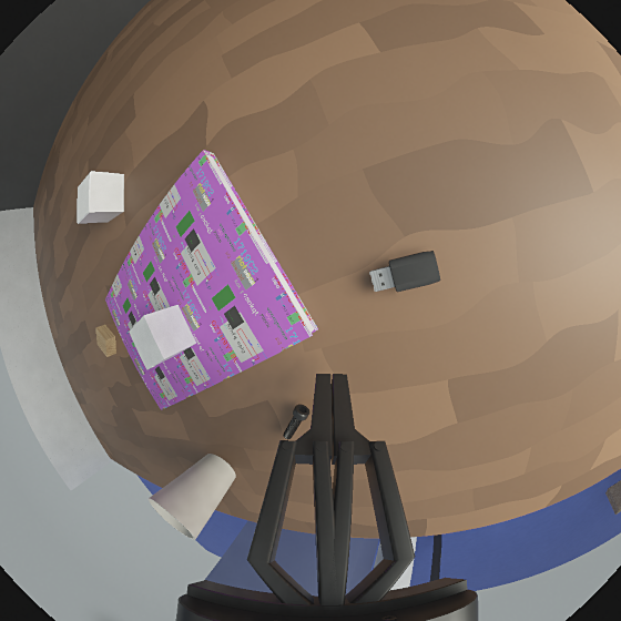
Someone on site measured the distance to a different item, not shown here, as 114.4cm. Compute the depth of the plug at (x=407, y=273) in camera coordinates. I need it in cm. 12.7cm
